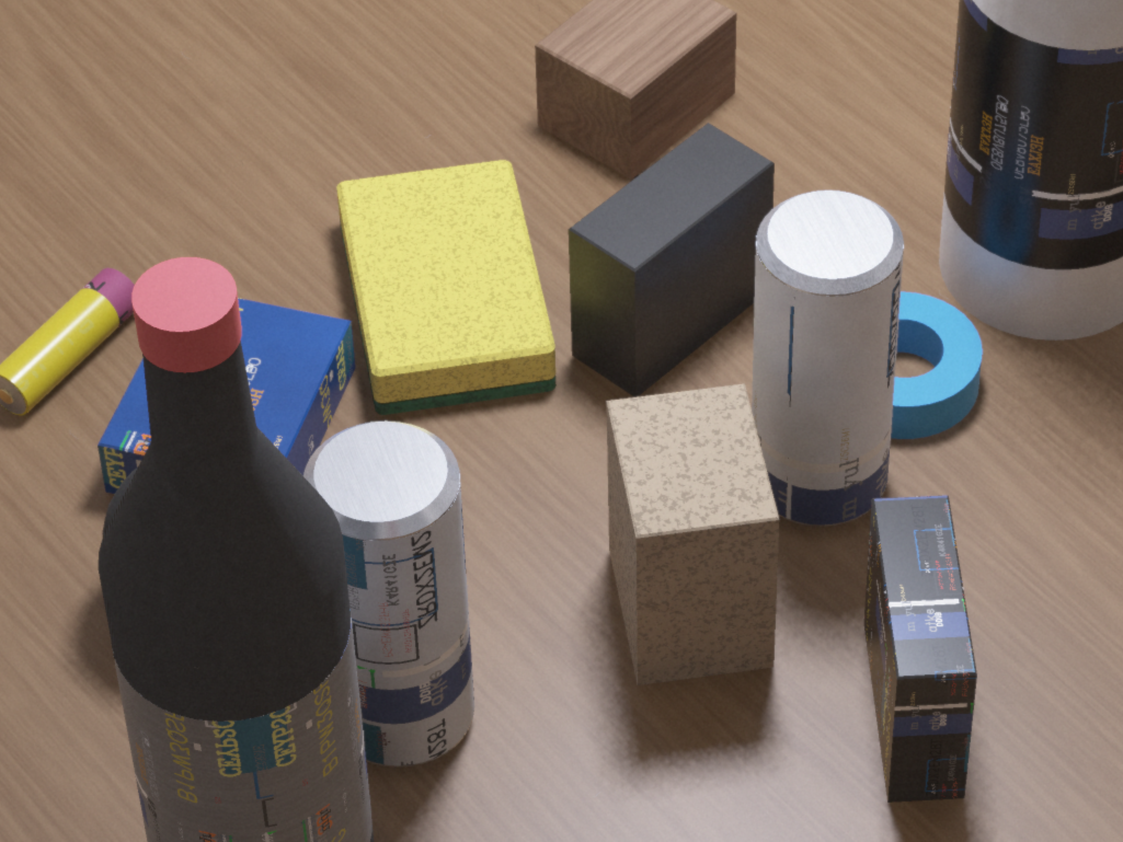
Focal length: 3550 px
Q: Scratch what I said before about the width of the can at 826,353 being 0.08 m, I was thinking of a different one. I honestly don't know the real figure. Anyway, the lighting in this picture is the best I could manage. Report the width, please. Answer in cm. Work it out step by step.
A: Distance from the camera ≈ 130.0 cm
Opposite edges: (752, 355), (895, 361)
Apparent size = sqrt((895 - 752)^2 + (361 - 355)^2) = 143 px
True size = distance from the camera * apparent size / focal length = 130.0 * 143 / 3550 = 5.2 cm
